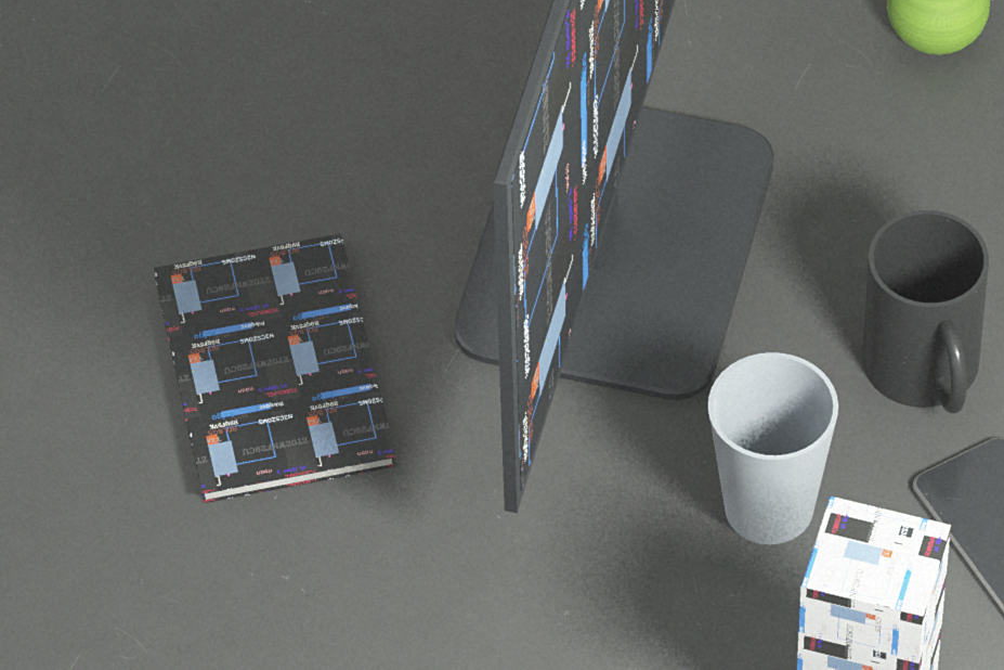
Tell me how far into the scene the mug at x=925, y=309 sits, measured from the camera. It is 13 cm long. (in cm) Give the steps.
Physical size = 13.0 cm (given)
Edges: (915, 405), (933, 210)
Size in the image = sqrt((933 - 915)^2 + (405 - 210)^2) = 196 px
Focal length: about 5180 px
Depth = focal length * physical size / size in the image = 5180 * 13.0 / 196 = 343.6 cm
